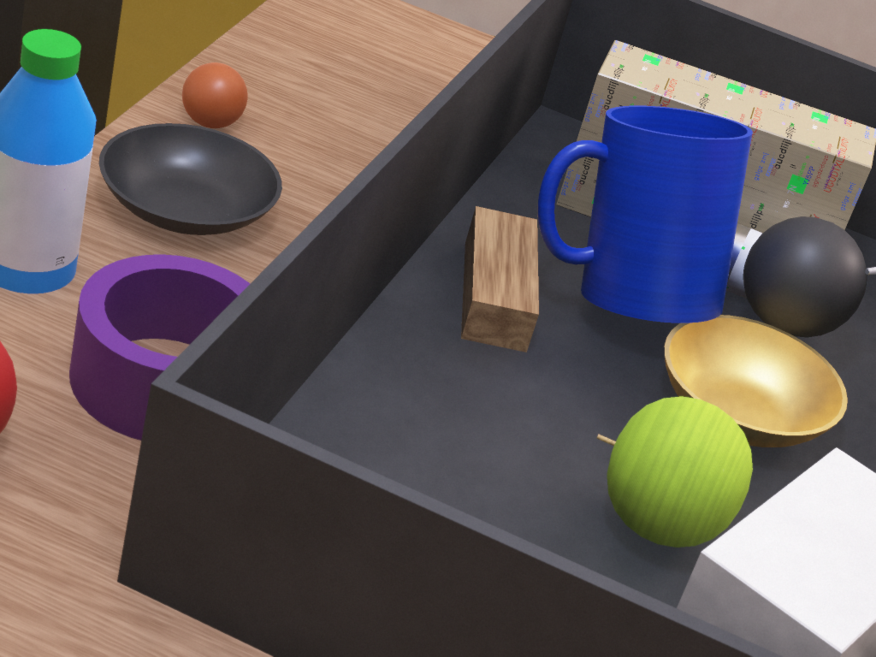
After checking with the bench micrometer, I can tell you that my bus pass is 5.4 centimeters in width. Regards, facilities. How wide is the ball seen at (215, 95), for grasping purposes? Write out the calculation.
Depth ≈ 115.0 cm
Endpoints: (182, 95), (246, 95)
Apparent size = 246 − 182 = 64 px
Focal length ≈ 1770 px
True size = depth × apparent size / focal length = 115.0 × 64 / 1770 = 4.2 cm
